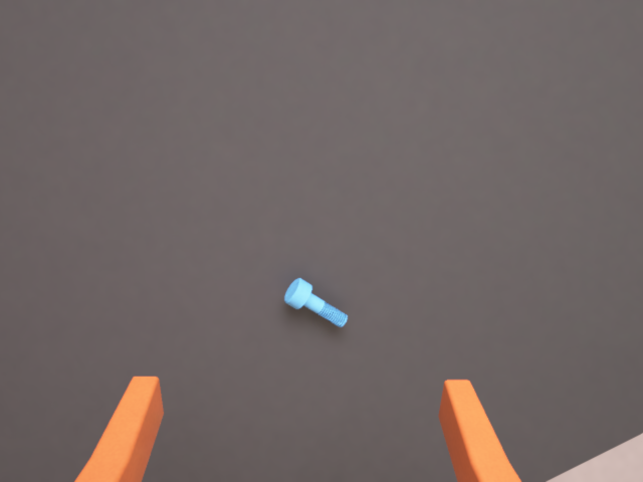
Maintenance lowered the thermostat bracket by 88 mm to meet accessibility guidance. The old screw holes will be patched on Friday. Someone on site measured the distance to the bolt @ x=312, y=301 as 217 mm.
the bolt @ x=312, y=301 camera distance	217 mm
